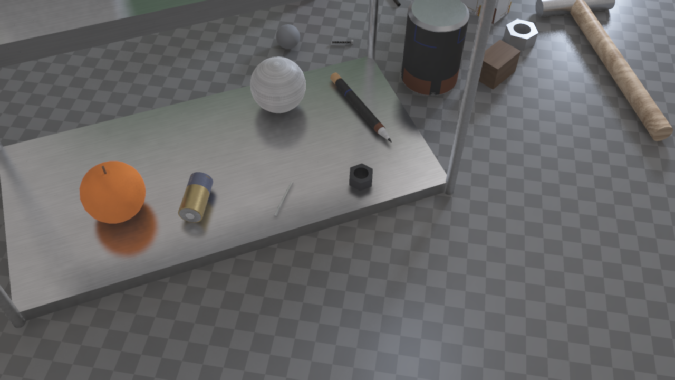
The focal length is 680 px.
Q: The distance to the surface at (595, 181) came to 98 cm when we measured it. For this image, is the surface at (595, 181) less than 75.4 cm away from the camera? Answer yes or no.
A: No
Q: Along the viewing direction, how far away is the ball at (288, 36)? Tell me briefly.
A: That's 113.1 cm.
